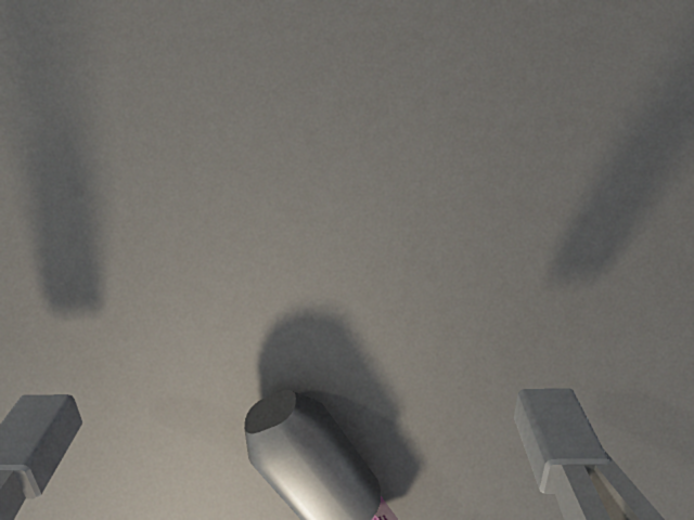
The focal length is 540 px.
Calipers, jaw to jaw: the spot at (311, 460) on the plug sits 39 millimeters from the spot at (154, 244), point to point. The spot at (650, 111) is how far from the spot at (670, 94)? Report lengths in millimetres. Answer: I get 3 millimeters.
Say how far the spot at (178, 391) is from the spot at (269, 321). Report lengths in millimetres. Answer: 21 millimeters
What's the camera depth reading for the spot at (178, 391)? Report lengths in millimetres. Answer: It's 88 millimeters away.
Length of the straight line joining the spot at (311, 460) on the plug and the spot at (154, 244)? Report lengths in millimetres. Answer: Straight line: 39 millimeters.
